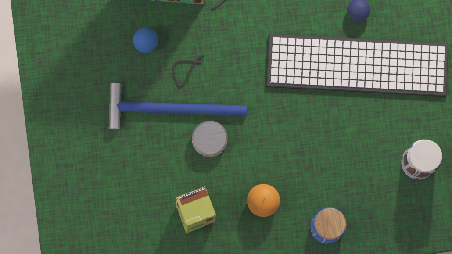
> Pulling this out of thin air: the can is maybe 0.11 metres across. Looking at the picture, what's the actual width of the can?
About 0.08 metres across.
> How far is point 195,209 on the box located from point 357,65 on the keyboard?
It's about 0.57 metres.
